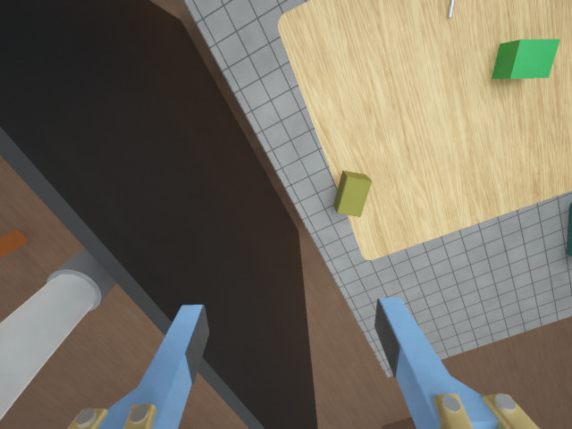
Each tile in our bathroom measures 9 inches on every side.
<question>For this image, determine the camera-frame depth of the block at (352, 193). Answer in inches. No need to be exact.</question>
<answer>16</answer>
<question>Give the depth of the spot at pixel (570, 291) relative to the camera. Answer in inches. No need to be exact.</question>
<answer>21</answer>
